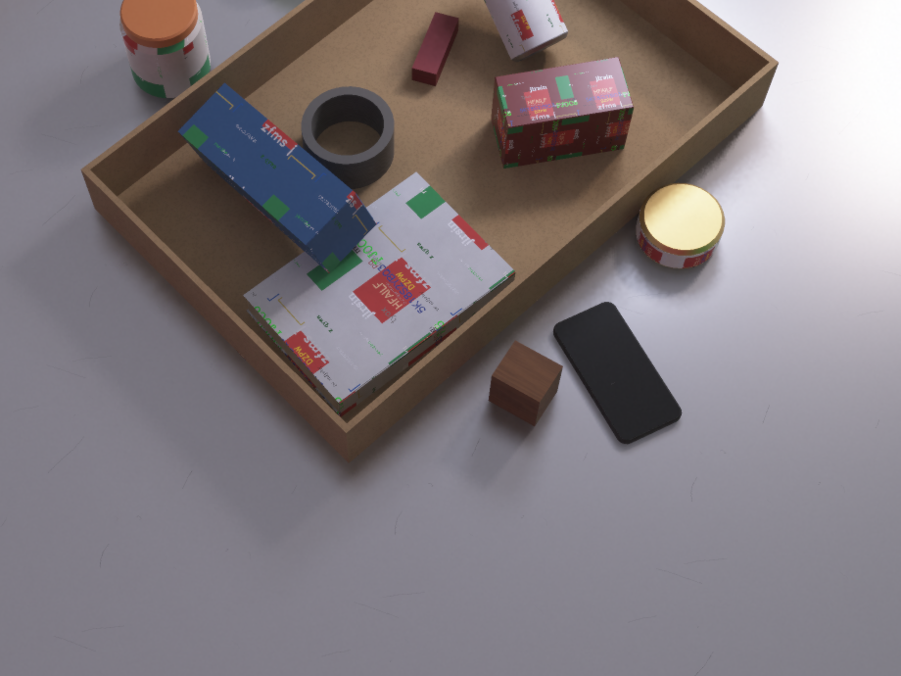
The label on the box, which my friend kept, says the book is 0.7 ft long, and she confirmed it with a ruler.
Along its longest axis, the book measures 0.7 ft.
